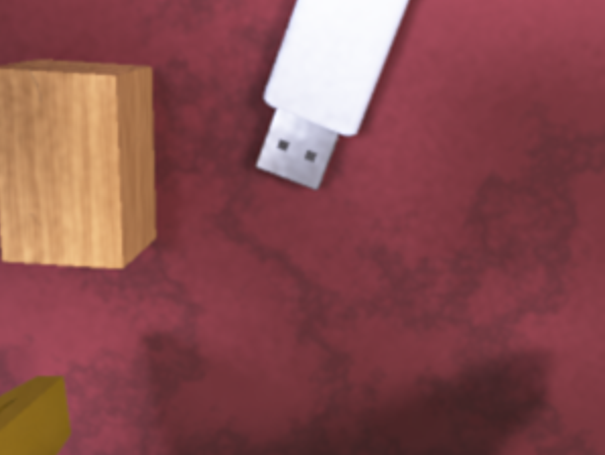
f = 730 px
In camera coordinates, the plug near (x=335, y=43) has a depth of 4.9 inches.
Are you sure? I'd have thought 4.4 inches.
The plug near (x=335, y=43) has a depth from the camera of 4.9 inches.
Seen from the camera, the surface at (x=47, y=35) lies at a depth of 5.5 inches.
